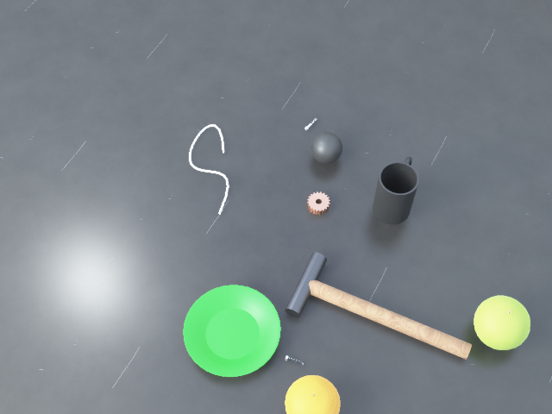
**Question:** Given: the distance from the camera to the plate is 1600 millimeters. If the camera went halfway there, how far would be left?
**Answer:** 800 millimeters

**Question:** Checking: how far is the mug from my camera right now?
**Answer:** 1736 millimeters

